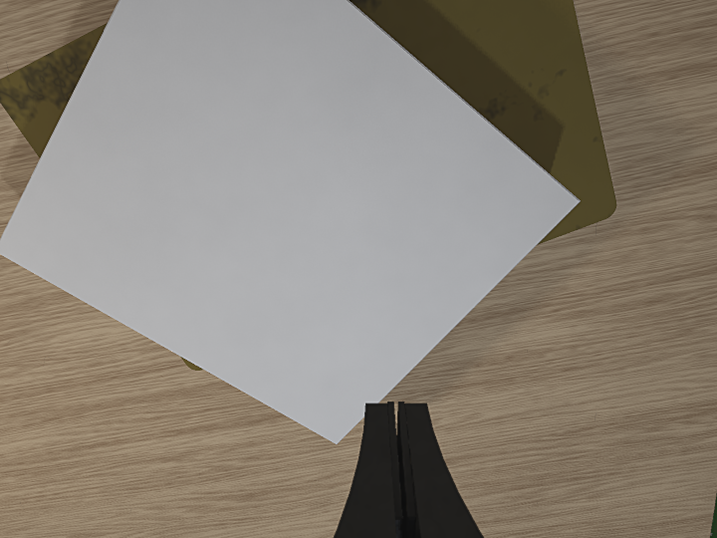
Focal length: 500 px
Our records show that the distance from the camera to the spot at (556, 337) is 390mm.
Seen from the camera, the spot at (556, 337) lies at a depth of 390mm.
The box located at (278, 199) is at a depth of 286mm.
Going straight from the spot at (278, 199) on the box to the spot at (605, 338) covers 275mm.
